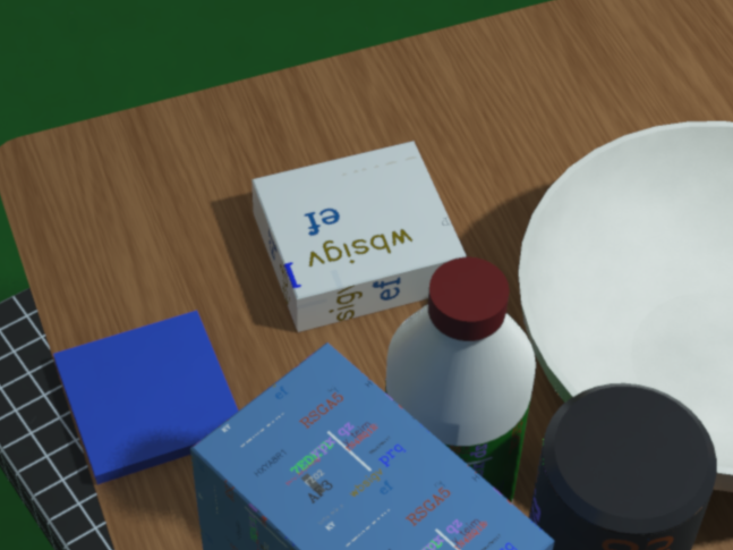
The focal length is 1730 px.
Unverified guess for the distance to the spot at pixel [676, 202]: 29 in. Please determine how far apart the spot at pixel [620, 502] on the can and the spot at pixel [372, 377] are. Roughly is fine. Around 8 in, point to point.
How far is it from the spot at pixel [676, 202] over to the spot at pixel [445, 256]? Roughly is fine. approx 5 in
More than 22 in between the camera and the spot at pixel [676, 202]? Yes.
